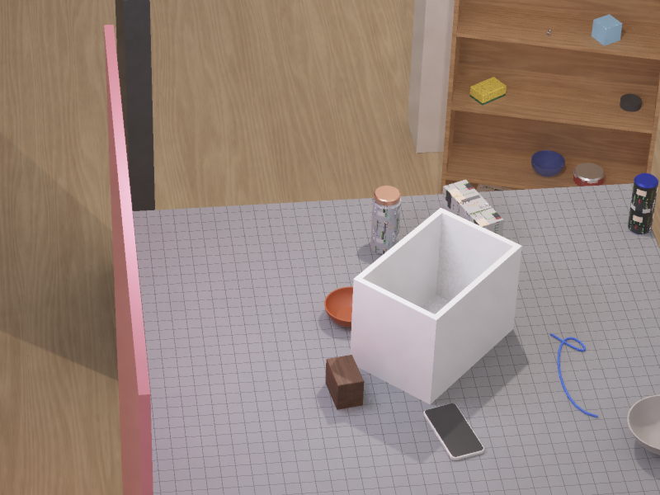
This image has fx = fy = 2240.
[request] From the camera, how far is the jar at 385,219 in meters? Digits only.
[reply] 4.77
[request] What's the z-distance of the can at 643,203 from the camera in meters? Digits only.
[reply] 4.86
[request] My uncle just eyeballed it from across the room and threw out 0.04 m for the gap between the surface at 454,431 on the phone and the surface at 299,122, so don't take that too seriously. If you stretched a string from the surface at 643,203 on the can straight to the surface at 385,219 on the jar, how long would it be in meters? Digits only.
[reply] 0.57
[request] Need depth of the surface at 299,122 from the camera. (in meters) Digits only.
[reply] 6.86
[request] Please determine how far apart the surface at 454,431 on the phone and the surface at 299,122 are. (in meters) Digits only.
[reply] 2.6
